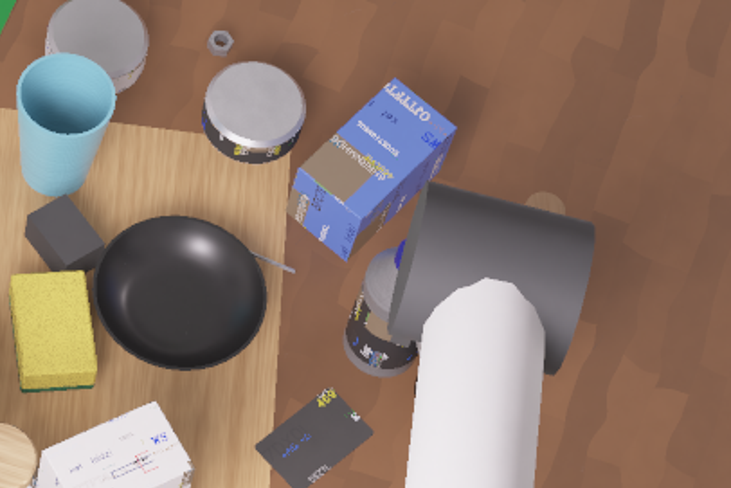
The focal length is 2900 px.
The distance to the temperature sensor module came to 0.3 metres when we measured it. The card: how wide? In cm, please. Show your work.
Distance from the camera ≈ 233.1 cm
Opposite edges: (294, 415), (334, 464)
Span in the image = sqrt((334 - 294)^2 + (464 - 415)^2) = 63 px
Actual span = distance from the camera * span in the image / focal length = 233.1 * 63 / 2900 = 5.1 cm
